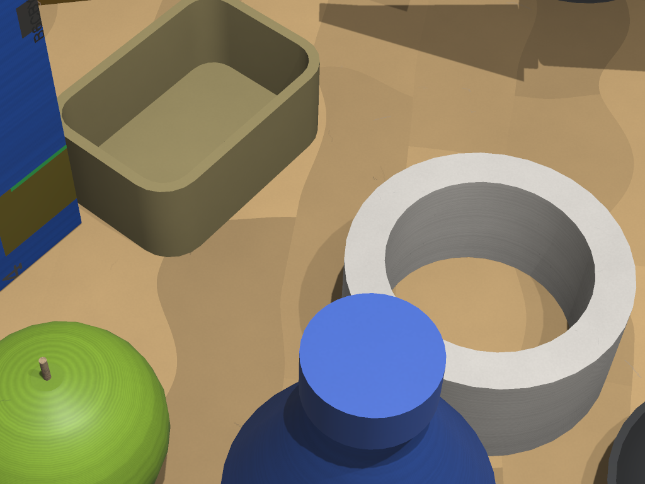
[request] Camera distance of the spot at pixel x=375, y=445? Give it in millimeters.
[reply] 268
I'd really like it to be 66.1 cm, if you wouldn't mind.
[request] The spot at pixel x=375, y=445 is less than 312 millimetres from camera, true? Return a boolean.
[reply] True
